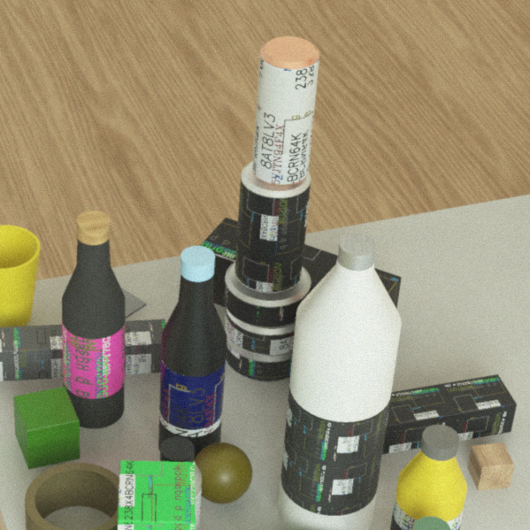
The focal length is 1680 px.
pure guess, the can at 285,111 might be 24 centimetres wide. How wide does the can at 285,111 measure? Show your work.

Depth ≈ 152.5 cm
Edge pixels: (256, 108), (313, 113)
Apparent span = √((313 - 256)² + (113 - 108)²) = 57 px
Real span = depth × apparent span / focal length = 152.5 × 57 / 1680 = 5.2 cm
